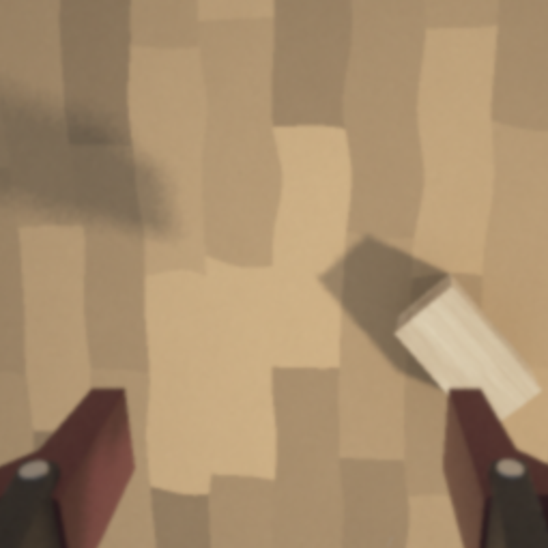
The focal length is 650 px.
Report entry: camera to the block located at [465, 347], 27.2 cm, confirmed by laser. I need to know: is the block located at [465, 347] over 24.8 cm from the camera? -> Yes
